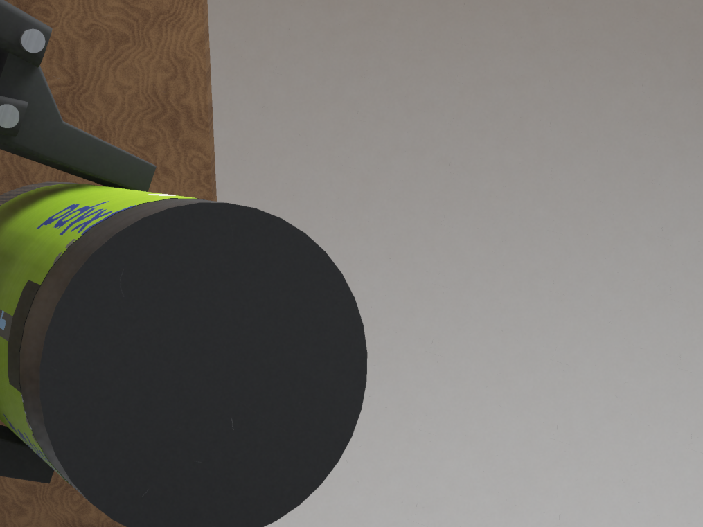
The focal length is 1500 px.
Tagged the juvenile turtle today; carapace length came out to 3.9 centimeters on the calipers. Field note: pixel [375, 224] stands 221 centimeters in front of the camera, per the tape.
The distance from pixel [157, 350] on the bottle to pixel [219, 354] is 1 centimeter.
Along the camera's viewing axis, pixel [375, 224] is 221 centimeters out.
